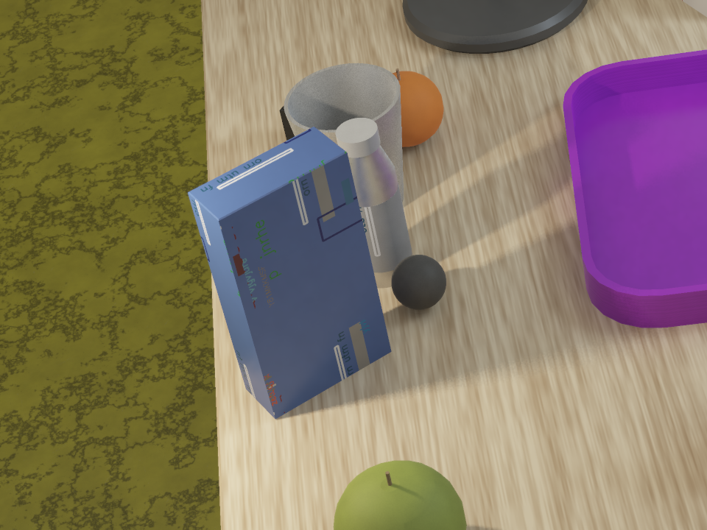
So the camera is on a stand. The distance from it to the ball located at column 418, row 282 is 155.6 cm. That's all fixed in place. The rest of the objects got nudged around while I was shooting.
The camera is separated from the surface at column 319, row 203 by 142.8 cm.
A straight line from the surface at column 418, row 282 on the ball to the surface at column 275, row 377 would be 15.6 cm long.
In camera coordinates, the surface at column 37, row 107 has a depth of 356.5 cm.
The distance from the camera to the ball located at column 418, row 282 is 155.6 cm.
